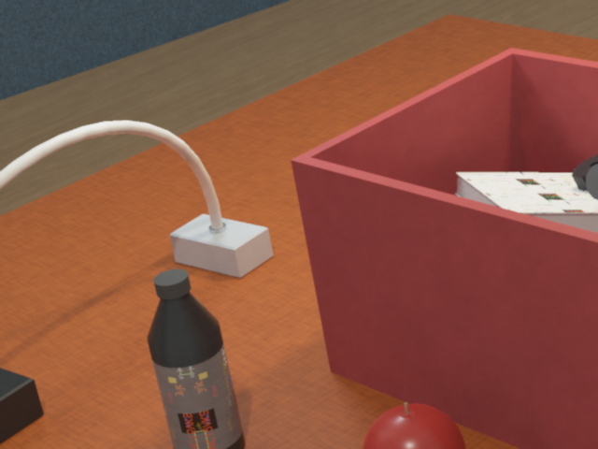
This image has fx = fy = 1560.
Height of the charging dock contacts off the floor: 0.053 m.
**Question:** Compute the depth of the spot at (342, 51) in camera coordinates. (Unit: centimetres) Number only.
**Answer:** 475

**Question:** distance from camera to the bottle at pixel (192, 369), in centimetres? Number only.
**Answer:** 132

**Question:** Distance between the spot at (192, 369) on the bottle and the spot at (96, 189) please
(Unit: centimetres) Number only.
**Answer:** 72

